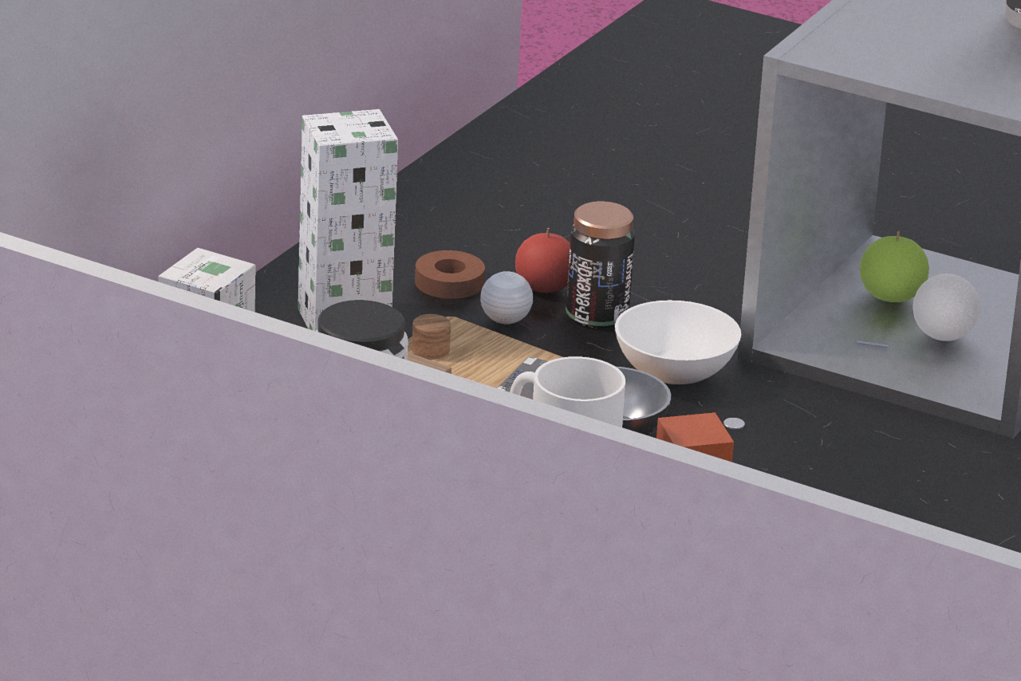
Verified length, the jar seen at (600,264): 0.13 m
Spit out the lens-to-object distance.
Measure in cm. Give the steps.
Physical size ≈ 13.0 cm (your figure)
Opposite edges: (596, 328), (604, 202)
Size in pixels = sqrt((604 - 596)^2 + (328 - 202)^2) = 126 px
Focal length ≈ 3780 px
Depth = focal length * physical size / size in pixels = 3780 * 13.0 / 126 = 390.0 cm
